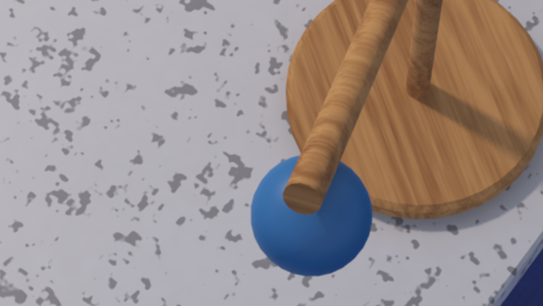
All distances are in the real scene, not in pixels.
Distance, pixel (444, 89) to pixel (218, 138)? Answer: ~116 millimetres
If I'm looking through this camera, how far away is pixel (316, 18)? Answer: ~882 millimetres
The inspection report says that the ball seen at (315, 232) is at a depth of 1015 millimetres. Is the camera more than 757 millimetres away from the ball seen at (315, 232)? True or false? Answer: true
